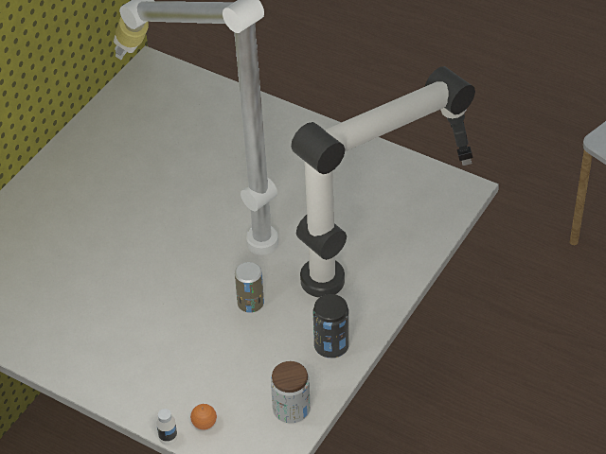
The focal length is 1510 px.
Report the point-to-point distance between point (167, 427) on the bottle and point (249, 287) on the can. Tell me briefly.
Roughly 0.42 m in a straight line.
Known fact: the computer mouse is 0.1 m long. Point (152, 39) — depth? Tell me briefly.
Around 5.71 m.
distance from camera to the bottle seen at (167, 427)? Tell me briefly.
The depth is 3.39 m.
